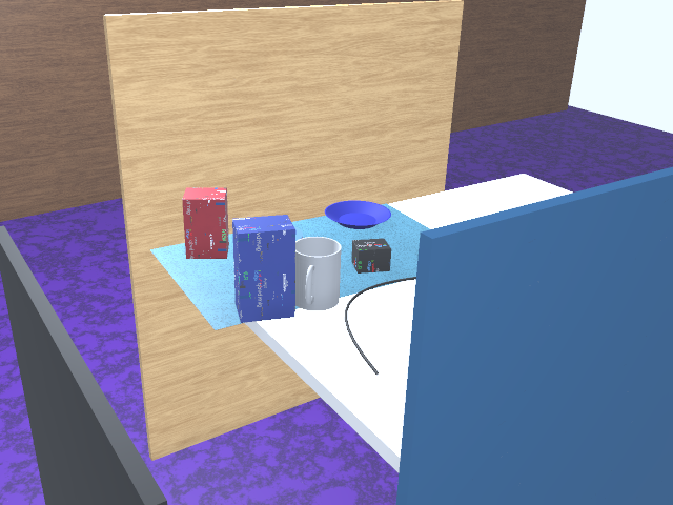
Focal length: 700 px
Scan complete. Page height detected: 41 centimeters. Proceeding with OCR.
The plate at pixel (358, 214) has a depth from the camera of 165 centimeters.
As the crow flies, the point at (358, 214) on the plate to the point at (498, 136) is 386 centimeters.
